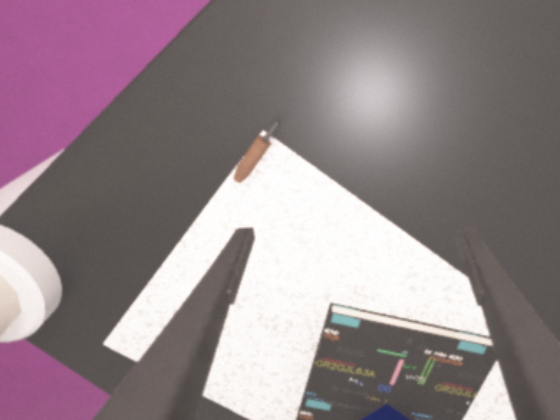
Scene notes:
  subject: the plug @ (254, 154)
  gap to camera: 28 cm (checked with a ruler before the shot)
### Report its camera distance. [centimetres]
28 cm

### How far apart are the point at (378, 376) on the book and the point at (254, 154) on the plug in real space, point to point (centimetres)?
About 21.4 cm

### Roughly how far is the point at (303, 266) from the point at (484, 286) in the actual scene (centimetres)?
About 18.2 cm

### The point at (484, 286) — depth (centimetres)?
About 16 cm

